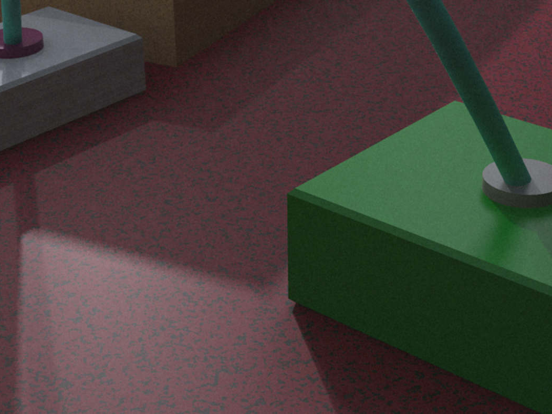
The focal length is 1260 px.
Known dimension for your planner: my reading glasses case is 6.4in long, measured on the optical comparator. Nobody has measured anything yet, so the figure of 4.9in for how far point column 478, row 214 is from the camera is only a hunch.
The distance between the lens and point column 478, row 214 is 16.5in.
